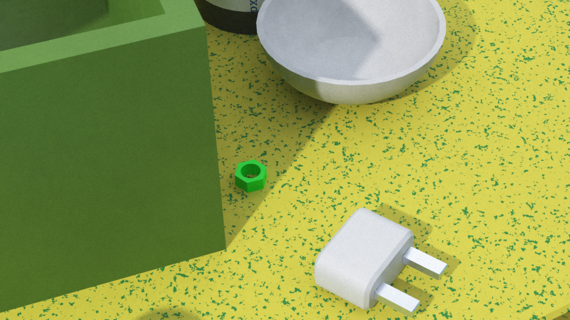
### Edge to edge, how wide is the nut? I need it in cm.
around 1.4 cm

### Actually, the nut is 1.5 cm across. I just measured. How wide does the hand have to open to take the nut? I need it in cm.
1.5 cm

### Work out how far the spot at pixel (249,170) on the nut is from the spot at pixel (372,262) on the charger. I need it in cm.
around 9.1 cm

